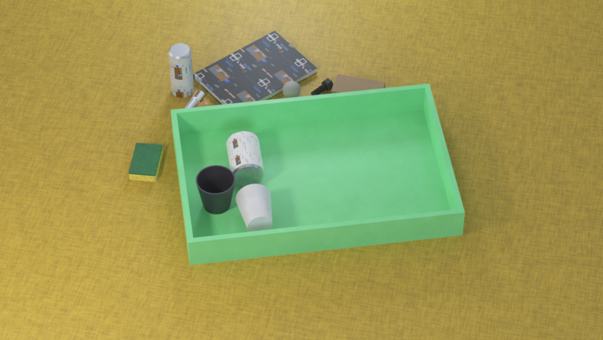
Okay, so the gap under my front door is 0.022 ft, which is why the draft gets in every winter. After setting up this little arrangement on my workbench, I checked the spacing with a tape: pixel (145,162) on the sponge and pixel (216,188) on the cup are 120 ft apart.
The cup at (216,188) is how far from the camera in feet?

about 12.6 ft

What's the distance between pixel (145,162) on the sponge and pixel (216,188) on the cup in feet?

That 120 ft doesn't fit this picture. I'd estimate 0.6 ft.

